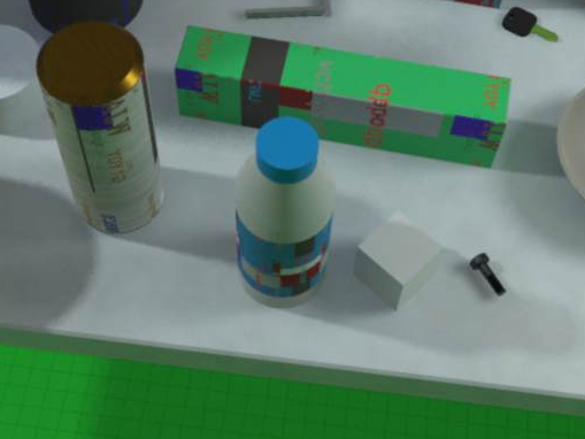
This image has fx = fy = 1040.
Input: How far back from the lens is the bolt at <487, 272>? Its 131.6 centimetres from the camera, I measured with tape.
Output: The camera is 131.6 centimetres from the bolt at <487, 272>.
